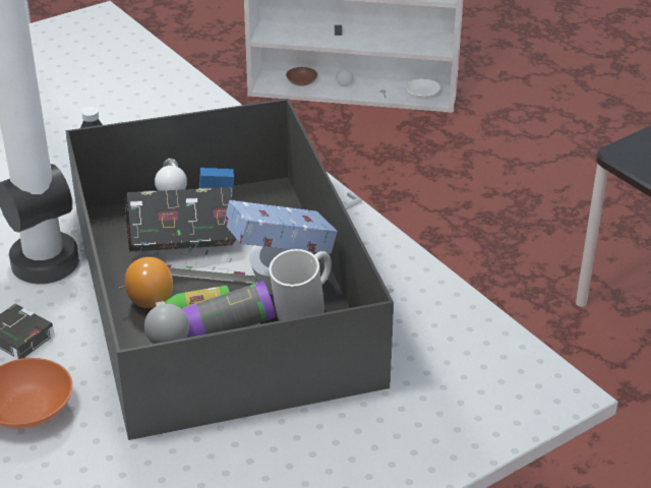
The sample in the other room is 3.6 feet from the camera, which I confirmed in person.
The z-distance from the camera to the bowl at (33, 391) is 6.3 feet.
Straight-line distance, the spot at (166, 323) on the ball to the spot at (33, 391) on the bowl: 0.8 feet.
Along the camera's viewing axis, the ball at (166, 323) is 6.1 feet out.
